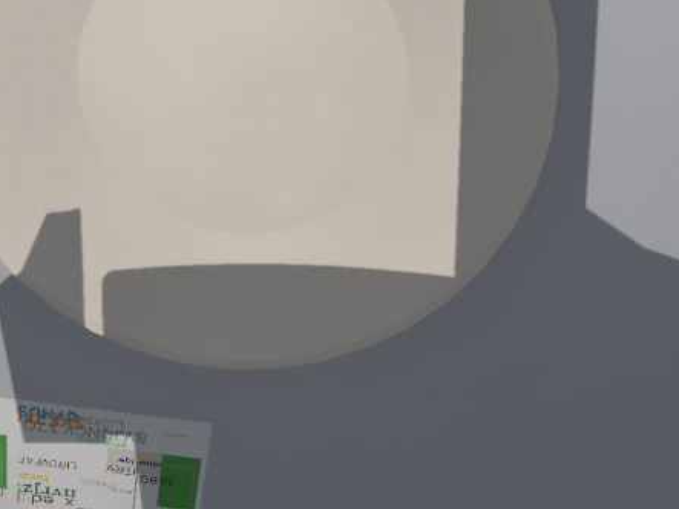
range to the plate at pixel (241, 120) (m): 0.248
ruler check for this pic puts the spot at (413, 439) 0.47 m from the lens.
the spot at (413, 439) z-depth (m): 0.47
